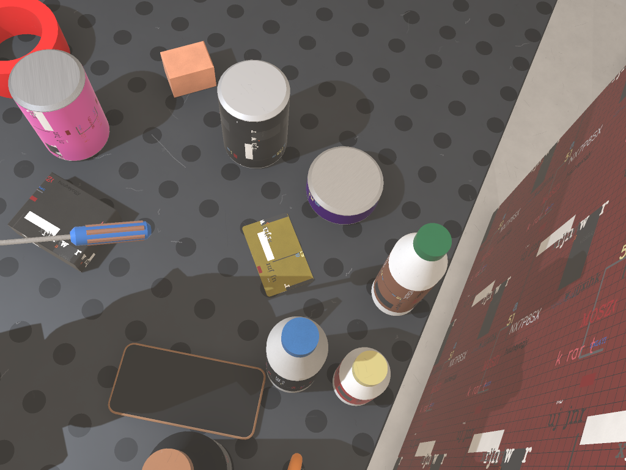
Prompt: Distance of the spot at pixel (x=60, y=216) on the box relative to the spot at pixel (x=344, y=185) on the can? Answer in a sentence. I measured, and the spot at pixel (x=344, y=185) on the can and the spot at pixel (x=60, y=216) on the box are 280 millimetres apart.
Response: A string stretched from the spot at pixel (x=344, y=185) on the can to the spot at pixel (x=60, y=216) on the box would measure 280 millimetres.

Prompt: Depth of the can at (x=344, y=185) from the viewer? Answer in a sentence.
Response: The range from the camera to the can at (x=344, y=185) is 613 millimetres.

